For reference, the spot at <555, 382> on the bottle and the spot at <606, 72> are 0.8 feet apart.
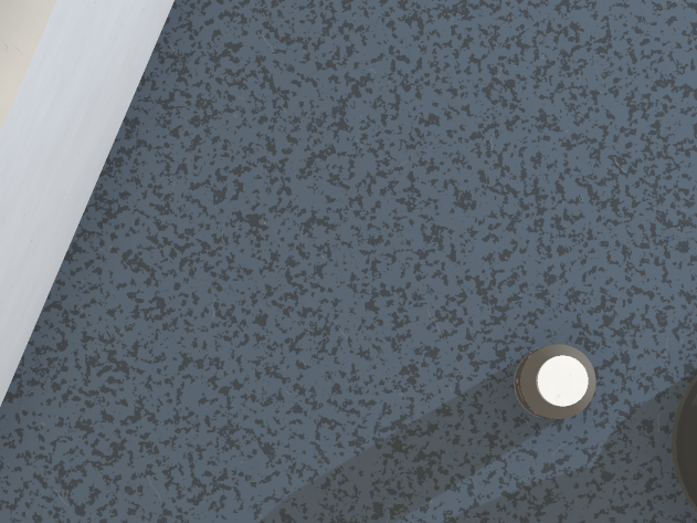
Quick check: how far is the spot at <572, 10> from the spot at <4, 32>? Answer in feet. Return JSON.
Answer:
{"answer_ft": 2.1}
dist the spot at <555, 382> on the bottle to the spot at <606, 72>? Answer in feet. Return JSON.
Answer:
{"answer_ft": 0.8}
